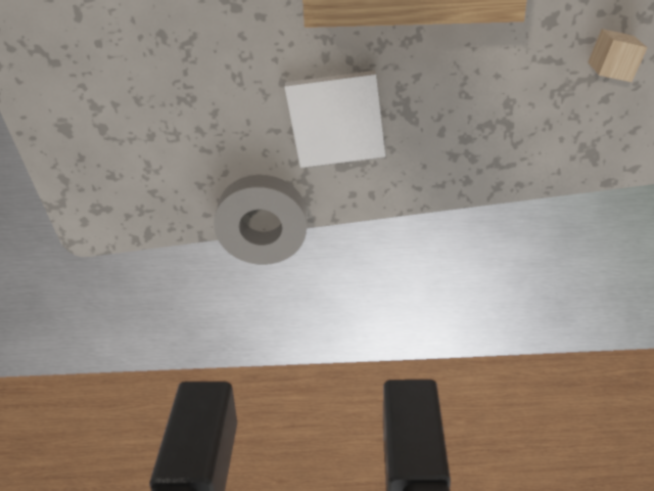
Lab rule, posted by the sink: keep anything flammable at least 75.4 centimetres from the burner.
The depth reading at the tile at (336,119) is 47 centimetres.
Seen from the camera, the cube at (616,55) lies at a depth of 42.7 centimetres.
